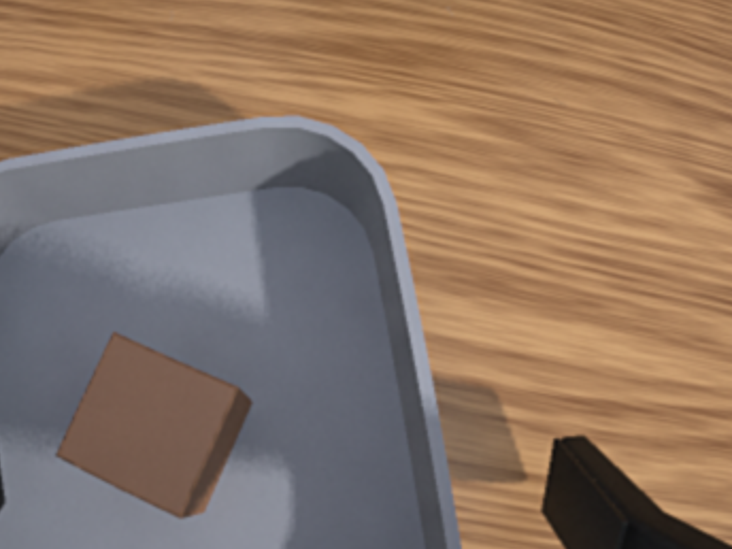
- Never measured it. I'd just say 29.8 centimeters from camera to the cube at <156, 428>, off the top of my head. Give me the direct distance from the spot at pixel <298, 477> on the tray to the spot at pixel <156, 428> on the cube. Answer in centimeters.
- roughly 3.6 centimeters
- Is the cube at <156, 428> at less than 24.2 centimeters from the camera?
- yes
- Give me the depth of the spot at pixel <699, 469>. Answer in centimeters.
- roughly 14.8 centimeters
